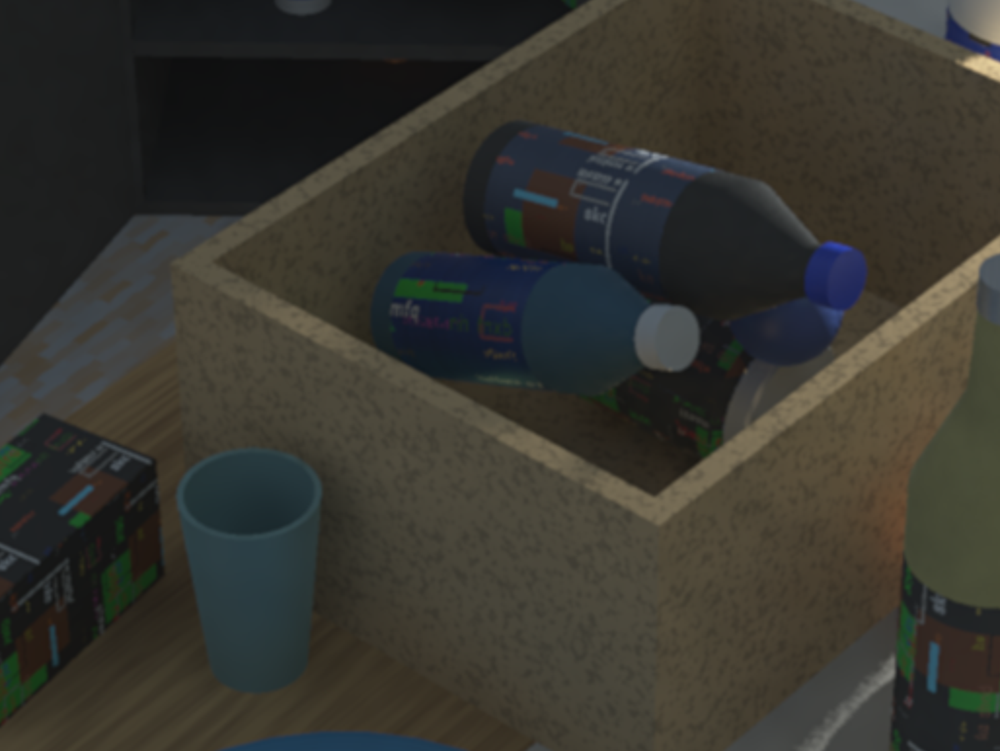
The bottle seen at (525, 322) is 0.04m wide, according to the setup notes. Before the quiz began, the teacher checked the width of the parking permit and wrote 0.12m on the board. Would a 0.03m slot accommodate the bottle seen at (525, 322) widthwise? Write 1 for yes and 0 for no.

0

